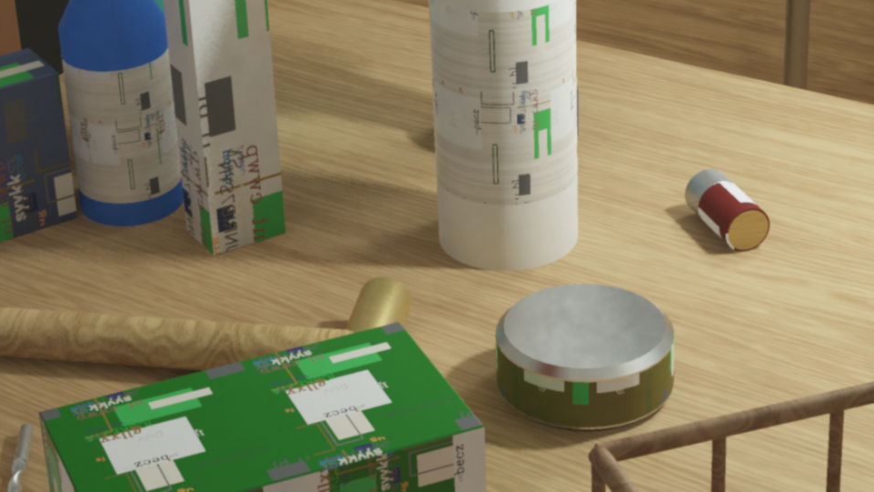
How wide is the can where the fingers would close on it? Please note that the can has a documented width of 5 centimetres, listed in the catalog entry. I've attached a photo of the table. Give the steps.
Actual size = 5.0 cm, as given
There's nothing to calculate: the width is 5.0 cm.
